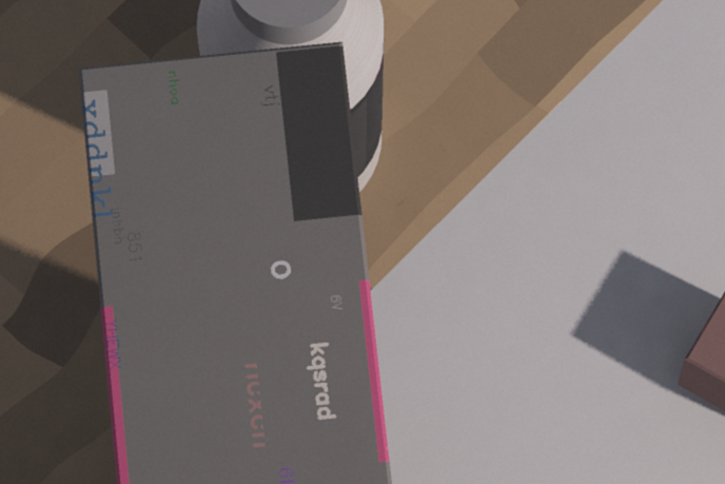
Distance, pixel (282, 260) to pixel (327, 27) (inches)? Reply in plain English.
~8in
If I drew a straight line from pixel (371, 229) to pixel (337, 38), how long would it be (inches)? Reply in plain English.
Roughly 4in.
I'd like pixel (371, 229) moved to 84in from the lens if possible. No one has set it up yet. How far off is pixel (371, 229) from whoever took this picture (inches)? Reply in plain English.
Depth: 48in.
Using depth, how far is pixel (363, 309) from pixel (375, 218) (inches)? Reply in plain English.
Close to 12in.
